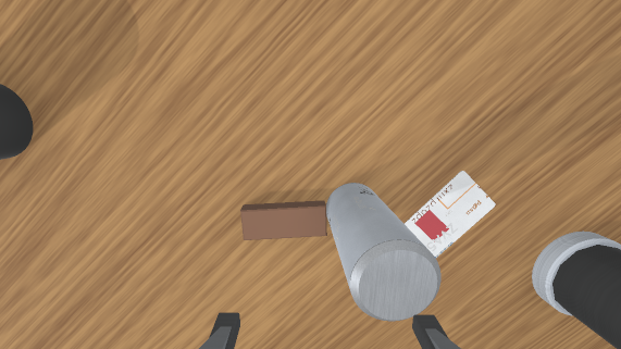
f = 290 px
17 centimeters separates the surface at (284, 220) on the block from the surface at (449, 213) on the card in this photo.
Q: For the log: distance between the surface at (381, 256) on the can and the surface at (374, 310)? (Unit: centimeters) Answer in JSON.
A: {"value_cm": 3.5}
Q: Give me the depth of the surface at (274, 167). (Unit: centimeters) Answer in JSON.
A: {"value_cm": 28.6}
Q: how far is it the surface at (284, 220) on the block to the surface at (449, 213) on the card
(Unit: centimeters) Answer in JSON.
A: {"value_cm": 17}
